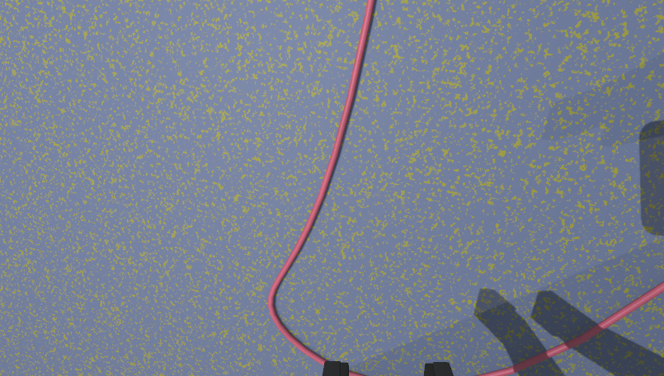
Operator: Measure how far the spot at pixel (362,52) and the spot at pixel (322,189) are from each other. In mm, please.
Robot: Approximately 76 millimetres
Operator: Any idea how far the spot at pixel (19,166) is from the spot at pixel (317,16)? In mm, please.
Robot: Approximately 229 millimetres
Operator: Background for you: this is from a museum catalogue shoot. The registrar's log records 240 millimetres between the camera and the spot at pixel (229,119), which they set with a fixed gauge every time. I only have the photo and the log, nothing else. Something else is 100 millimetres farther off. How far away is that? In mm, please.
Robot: 340 millimetres
